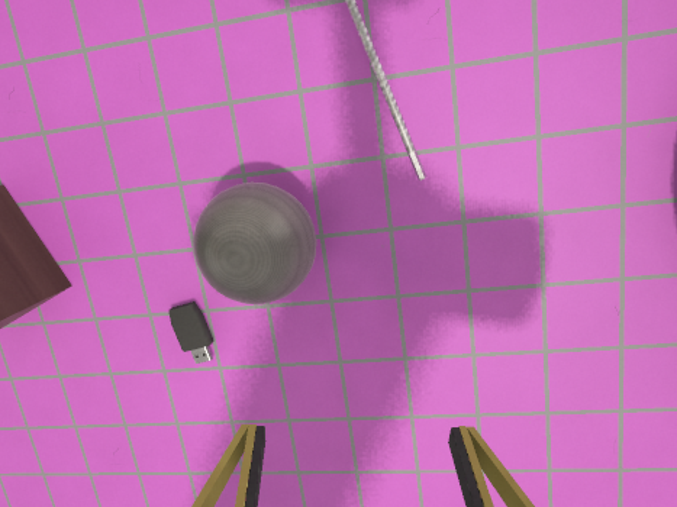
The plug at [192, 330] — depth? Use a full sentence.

The plug at [192, 330] has a depth from the camera of 219 millimetres.

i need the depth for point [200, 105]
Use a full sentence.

The range from the camera to point [200, 105] is 201 millimetres.

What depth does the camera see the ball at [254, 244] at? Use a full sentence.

The ball at [254, 244] sits 167 millimetres from the camera.

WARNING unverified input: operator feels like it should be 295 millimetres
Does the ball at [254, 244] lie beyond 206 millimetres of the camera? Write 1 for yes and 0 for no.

0

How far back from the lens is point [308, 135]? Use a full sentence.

The camera sees point [308, 135] at a depth of 197 millimetres.

